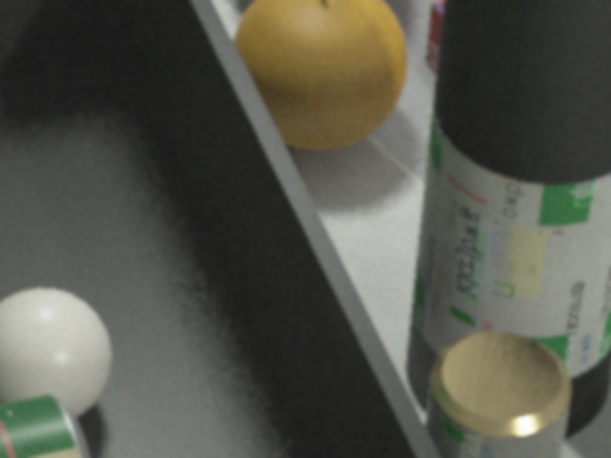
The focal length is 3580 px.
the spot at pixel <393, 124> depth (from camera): 5.4 feet
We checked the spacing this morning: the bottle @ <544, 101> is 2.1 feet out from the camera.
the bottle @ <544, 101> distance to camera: 2.1 feet
